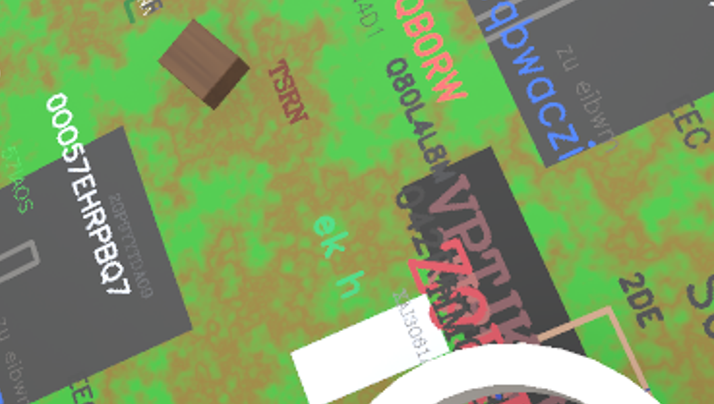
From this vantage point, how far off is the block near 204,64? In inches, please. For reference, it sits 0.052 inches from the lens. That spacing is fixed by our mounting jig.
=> Roughly 13.4 inches. The 0.052 inches figure must have the wrong number or unit.
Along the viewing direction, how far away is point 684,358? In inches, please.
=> Somewhere near 11.6 inches.
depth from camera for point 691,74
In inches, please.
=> The camera is 12.3 inches from point 691,74.
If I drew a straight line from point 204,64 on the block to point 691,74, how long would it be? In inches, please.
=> approx 5.4 inches
